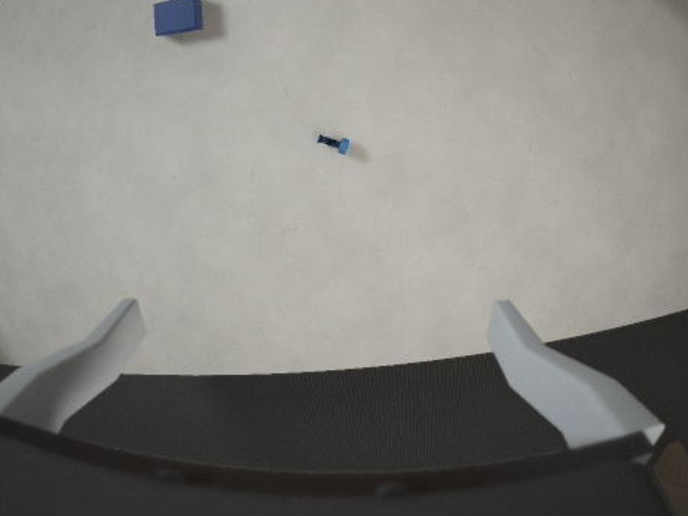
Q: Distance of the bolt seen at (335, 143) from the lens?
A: Approx. 36.2 cm.
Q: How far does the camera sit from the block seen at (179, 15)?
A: Approx. 29.5 cm.
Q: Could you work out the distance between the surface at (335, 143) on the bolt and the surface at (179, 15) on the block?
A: Approx. 19.7 cm.
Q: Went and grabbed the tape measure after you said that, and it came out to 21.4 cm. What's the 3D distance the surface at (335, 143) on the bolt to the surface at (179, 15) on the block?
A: 21.4 cm.
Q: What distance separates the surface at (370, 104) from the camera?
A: Approx. 38.5 cm.
